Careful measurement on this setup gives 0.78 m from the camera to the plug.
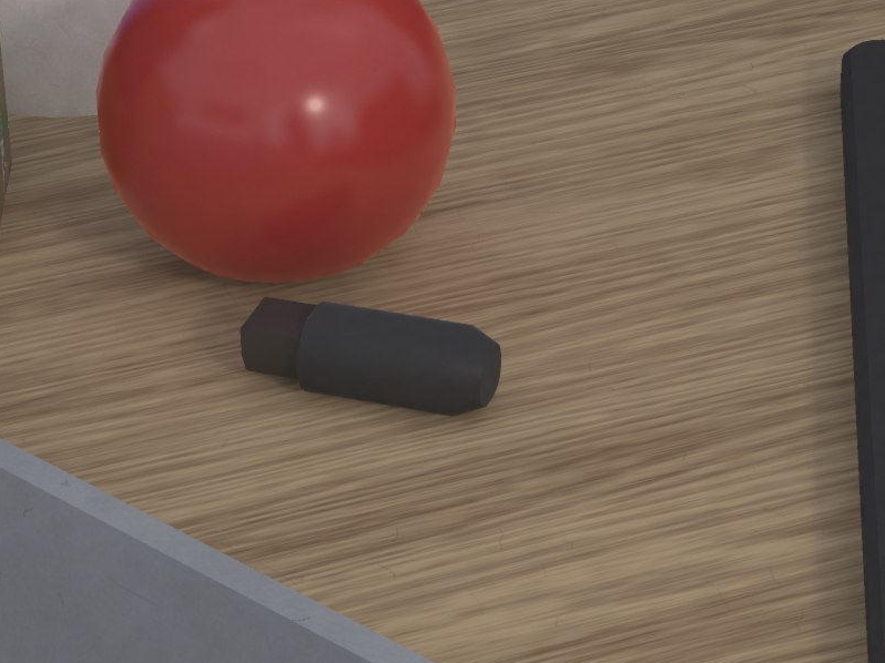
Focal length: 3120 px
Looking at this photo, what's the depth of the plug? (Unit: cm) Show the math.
Distance = 78.0 cm (from the question)
Answer: 78.0 cm
